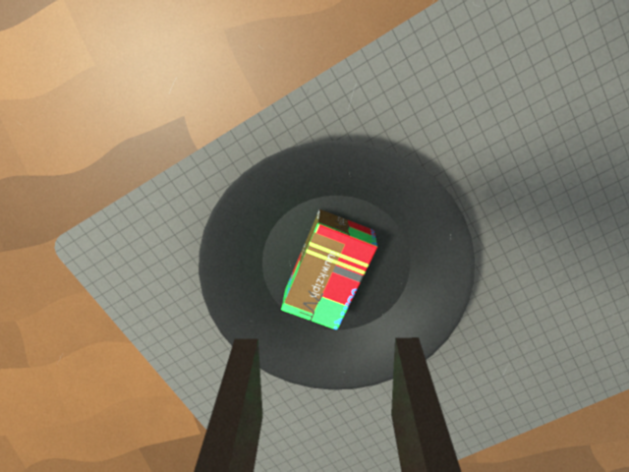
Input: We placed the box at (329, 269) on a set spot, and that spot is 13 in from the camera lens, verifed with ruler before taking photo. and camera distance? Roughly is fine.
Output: The depth is 13 in.
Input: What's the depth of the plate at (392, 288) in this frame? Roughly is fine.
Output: That's 15 in.
